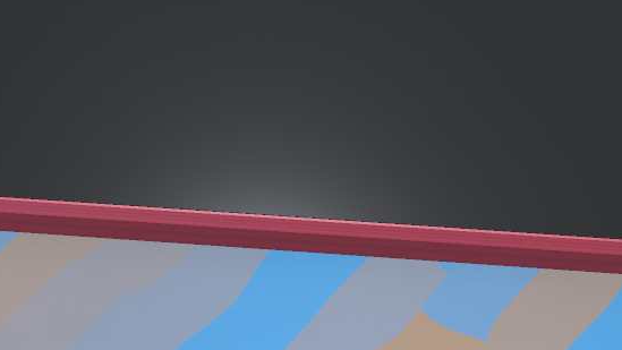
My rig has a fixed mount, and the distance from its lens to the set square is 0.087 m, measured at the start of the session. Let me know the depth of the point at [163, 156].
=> 0.269 m.
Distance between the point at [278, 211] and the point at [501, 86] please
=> 0.048 m.
